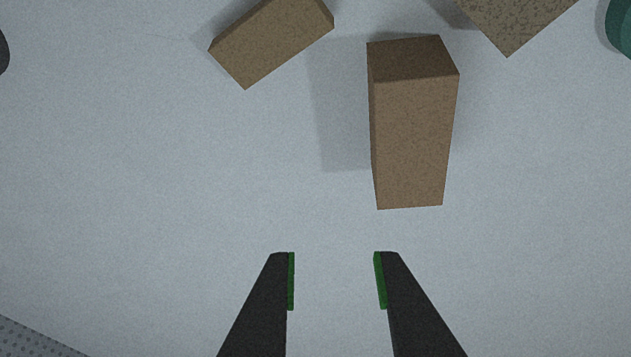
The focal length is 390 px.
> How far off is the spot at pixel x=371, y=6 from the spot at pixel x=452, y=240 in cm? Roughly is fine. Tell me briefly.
Roughly 33 cm.
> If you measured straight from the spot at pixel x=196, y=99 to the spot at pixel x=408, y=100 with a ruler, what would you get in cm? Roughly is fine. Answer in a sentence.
It's about 21 cm.
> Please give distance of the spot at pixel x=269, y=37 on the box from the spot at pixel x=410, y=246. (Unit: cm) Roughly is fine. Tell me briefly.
Roughly 35 cm in a straight line.
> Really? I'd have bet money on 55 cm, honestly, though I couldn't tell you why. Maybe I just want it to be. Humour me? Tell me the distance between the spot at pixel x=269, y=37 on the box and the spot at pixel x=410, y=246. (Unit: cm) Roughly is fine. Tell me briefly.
Roughly 35 cm in a straight line.
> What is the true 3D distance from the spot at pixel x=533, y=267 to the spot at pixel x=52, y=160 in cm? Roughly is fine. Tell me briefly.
roughly 64 cm
